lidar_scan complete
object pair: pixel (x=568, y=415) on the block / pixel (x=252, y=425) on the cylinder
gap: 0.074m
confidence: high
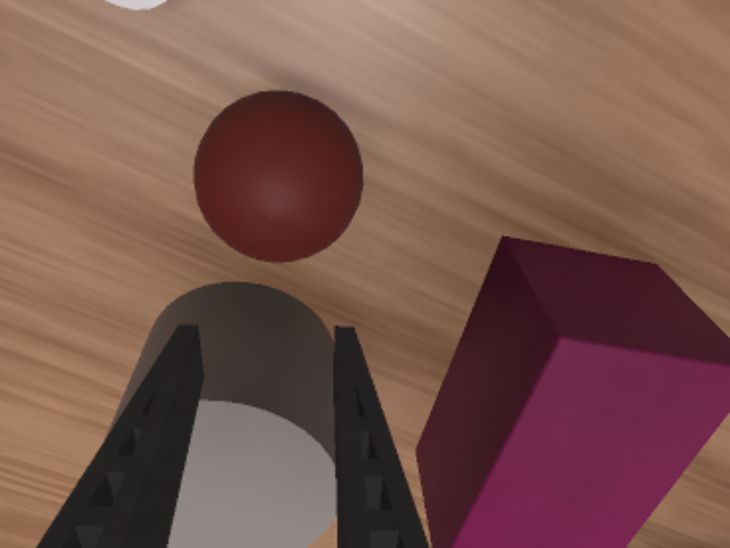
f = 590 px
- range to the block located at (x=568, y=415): 0.143m
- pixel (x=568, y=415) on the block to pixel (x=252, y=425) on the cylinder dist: 0.074m
